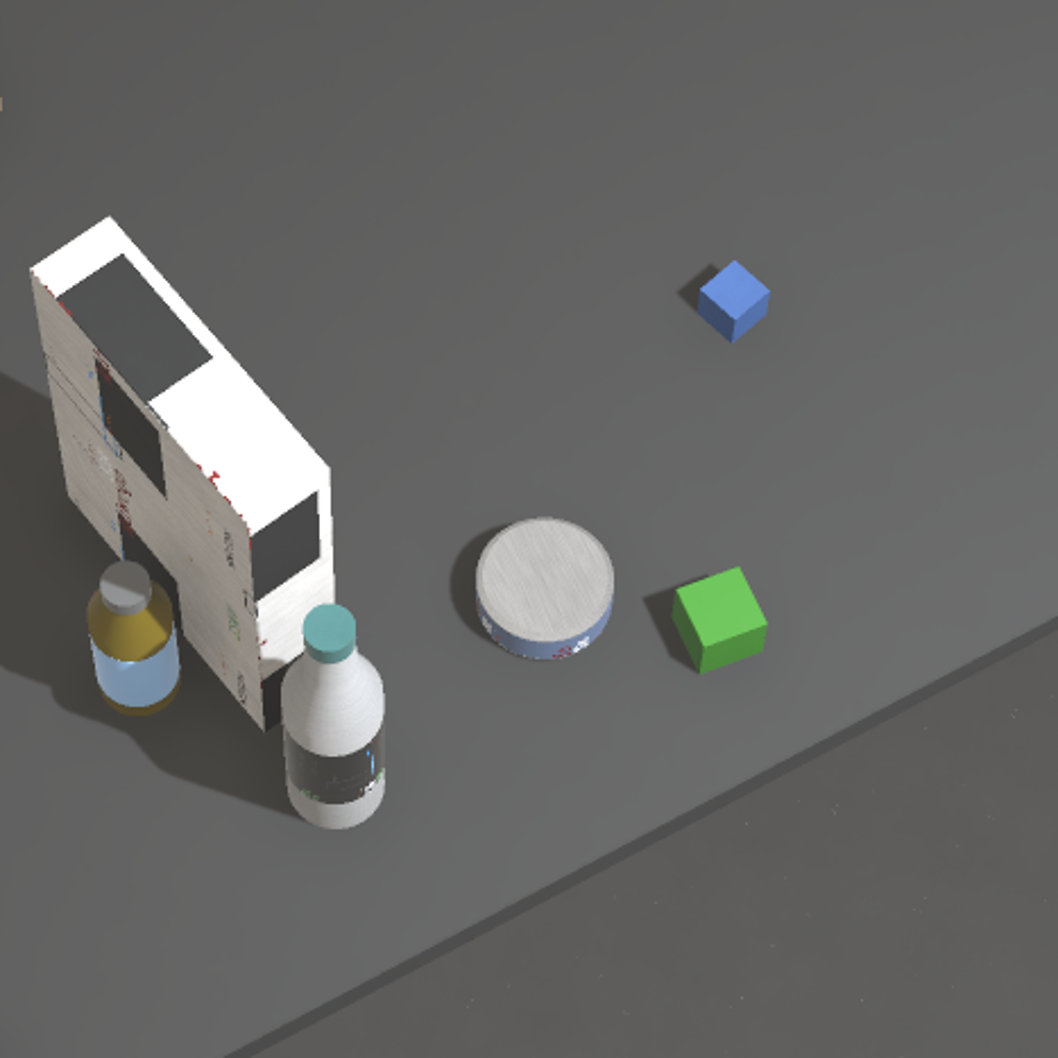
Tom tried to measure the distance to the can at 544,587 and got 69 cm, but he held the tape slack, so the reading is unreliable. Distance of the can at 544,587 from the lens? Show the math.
Physical span ≈ 8.3 cm
Edges: (476, 589), (612, 589)
Apparent span = 612 - 476 = 136 px
Focal length ≈ 3930 px
Depth = focal length * physical span / apparent span = 3930 * 8.3 / 136 = 239.8 cm
